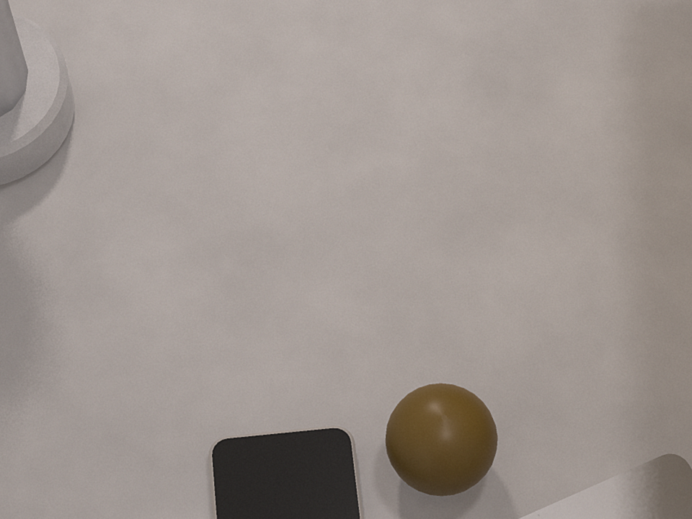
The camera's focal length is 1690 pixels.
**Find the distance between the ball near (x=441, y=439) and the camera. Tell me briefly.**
32.6in, roughly.

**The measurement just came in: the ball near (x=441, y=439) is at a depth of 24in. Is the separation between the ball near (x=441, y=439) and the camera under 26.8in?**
Yes.

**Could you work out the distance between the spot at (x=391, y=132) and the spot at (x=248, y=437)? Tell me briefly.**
Straight line: 6in.

